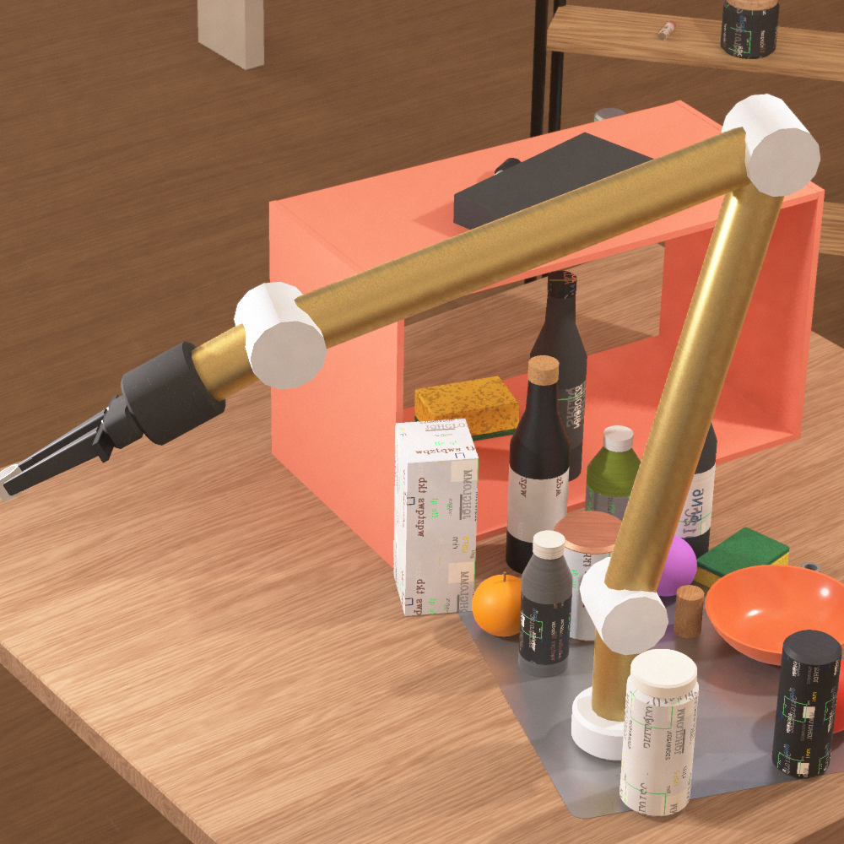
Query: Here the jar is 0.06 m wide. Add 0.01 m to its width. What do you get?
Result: 0.07 m
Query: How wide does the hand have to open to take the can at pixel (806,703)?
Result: ~0.05 m
